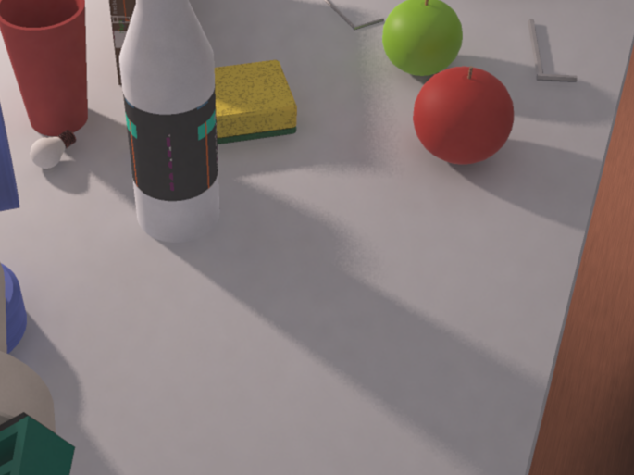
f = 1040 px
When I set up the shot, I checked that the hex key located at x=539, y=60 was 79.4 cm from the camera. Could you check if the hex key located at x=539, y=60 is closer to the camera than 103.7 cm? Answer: yes
